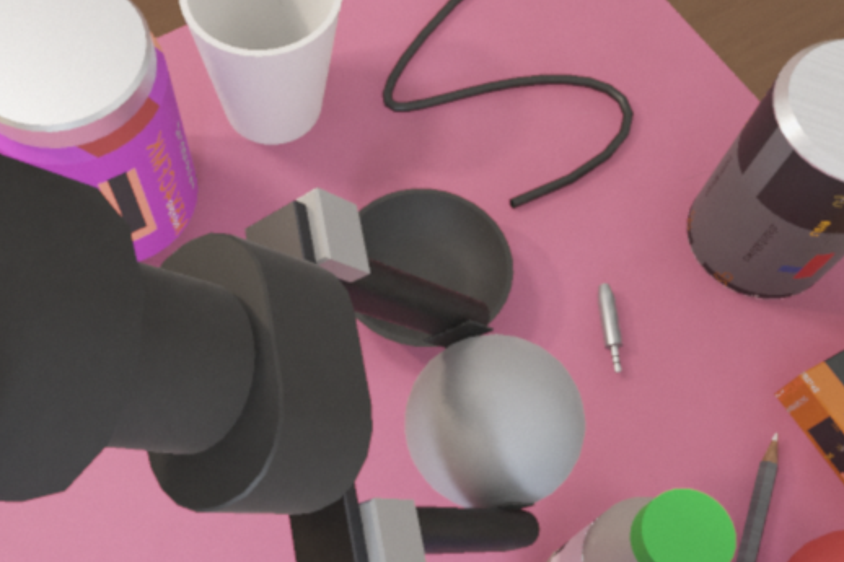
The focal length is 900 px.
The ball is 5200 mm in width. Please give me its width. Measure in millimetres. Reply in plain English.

That 5200 mm doesn't fit this picture. I'd estimate 63 mm.

